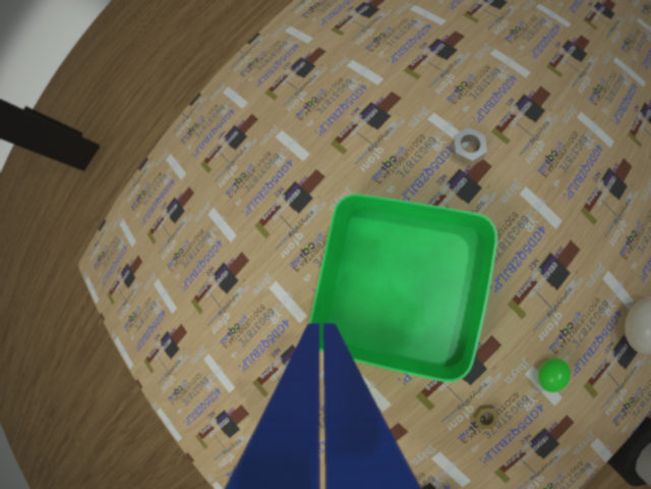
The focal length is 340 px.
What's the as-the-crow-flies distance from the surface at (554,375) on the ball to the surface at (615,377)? Approximately 116 mm
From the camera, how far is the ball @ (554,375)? Approximately 283 mm
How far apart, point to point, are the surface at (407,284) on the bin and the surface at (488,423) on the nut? Approximately 194 mm
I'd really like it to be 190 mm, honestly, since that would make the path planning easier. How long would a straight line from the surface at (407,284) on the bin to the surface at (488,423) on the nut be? Approximately 194 mm
